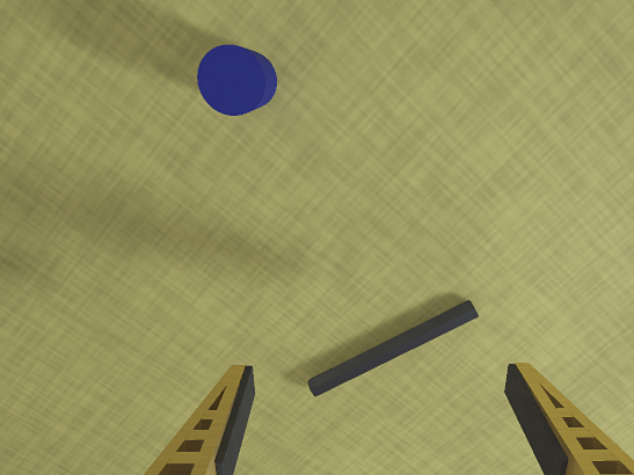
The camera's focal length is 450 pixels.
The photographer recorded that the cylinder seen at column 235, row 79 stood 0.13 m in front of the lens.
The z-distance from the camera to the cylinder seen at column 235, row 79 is 0.13 m.
